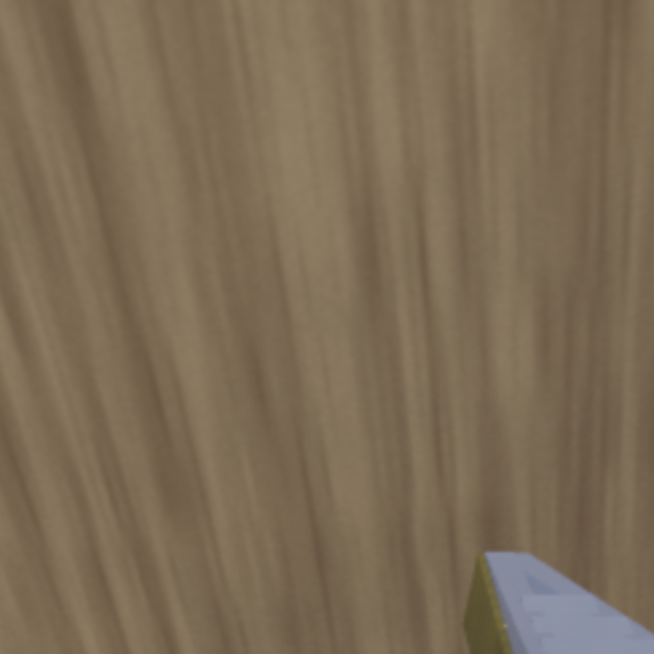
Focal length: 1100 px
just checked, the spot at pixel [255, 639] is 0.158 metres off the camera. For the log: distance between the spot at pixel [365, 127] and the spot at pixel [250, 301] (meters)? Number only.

0.024

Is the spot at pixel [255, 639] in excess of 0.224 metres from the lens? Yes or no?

No

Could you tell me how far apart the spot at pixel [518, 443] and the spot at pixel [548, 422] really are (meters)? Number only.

0.005

